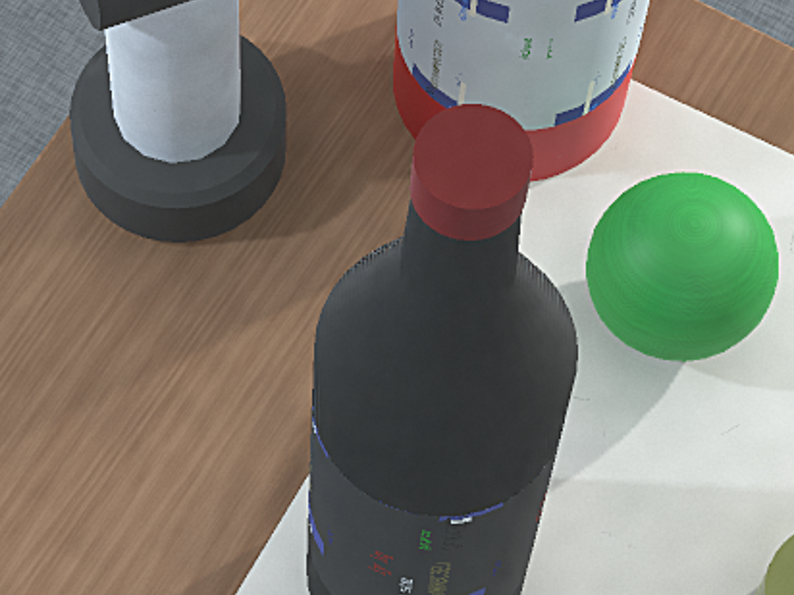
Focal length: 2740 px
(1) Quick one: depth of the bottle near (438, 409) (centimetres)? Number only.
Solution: 76.3
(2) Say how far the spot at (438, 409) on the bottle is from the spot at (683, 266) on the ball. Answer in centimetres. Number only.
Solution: 20.8
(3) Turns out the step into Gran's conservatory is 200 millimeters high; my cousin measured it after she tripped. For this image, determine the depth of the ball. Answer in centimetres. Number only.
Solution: 93.4
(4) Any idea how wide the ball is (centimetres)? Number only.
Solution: 6.5
